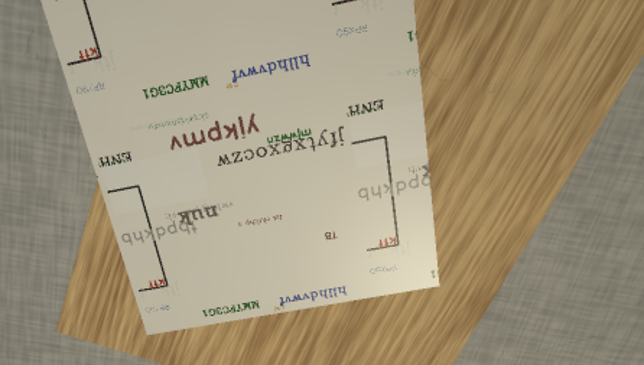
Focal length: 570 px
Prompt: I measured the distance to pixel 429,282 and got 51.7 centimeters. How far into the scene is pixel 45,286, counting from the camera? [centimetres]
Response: 47.1

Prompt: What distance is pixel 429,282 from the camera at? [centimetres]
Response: 51.7

